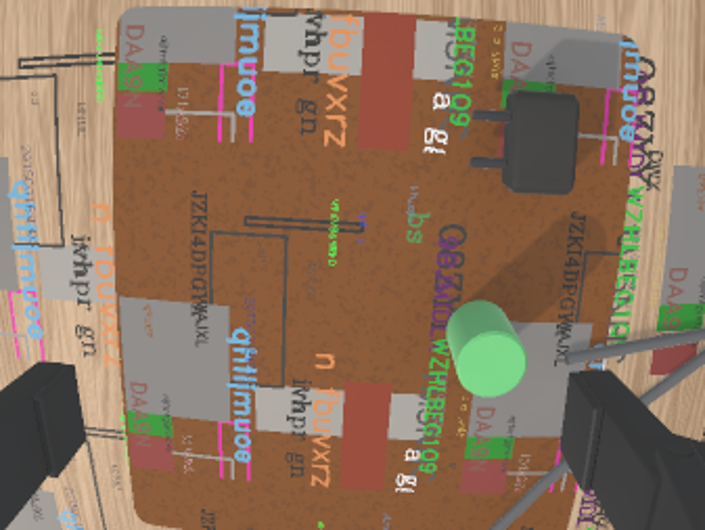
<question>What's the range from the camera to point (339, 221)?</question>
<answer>27.9cm from the camera.</answer>
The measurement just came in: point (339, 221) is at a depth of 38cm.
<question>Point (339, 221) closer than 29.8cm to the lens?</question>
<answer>no</answer>
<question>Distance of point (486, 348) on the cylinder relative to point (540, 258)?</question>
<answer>I get 7.6cm.</answer>
